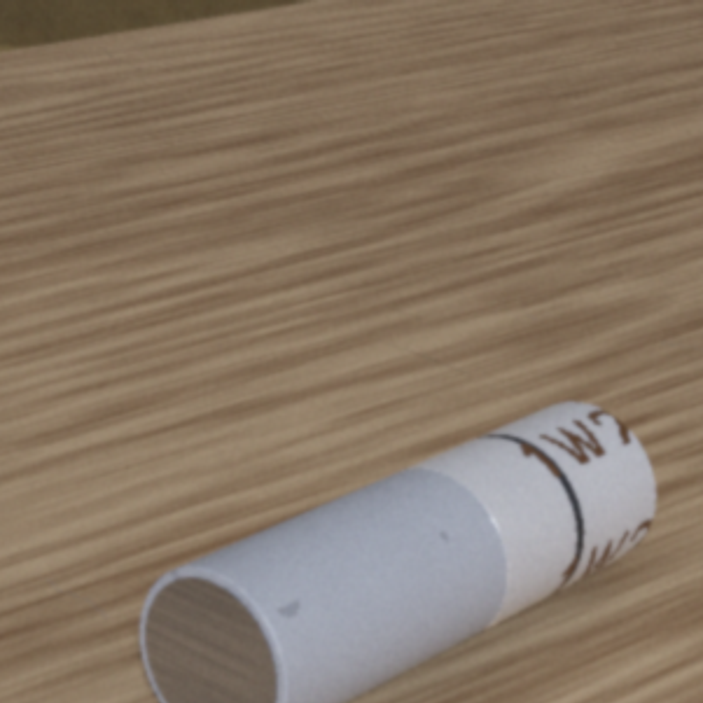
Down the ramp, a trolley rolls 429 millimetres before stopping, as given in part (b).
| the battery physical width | 20 millimetres |
